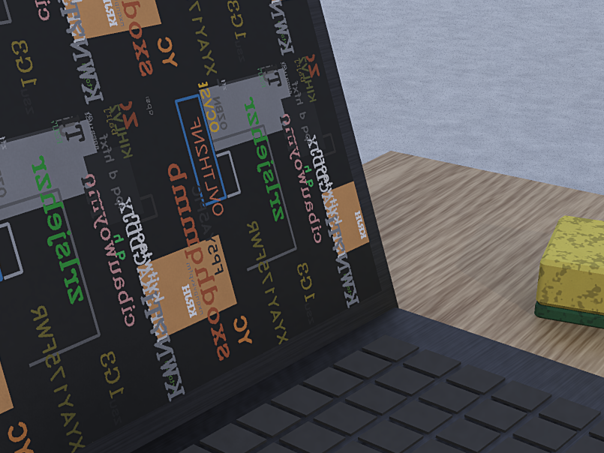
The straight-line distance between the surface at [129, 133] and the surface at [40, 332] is 78 mm.
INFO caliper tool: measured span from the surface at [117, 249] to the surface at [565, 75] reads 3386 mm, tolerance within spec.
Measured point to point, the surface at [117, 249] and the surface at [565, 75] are 3386 mm apart.
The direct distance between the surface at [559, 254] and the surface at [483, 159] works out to 2324 mm.
